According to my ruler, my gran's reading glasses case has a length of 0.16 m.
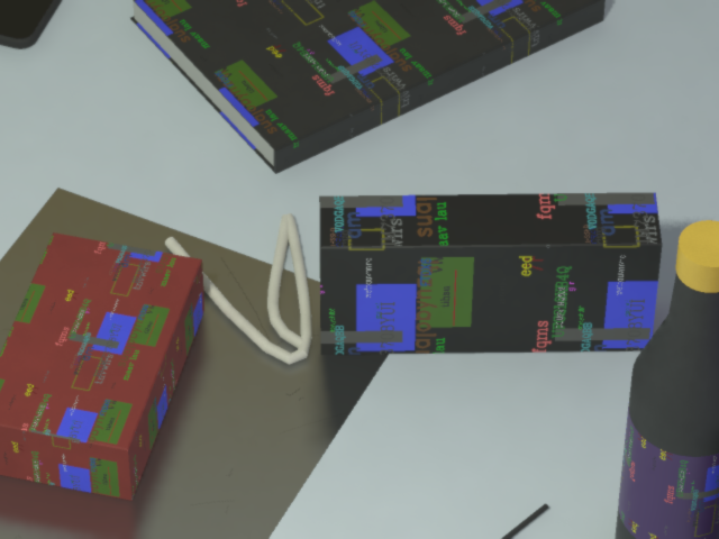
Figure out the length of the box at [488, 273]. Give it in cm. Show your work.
Depth ≈ 161.5 cm
Opposite edges: (321, 275), (659, 271)
Apparent span = sqrt((659 - 321)^2 + (275 - 271)^2) = 338 px
Focal length ≈ 3050 px
Real span = depth * apparent span / focal length = 161.5 * 338 / 3050 = 17.9 cm
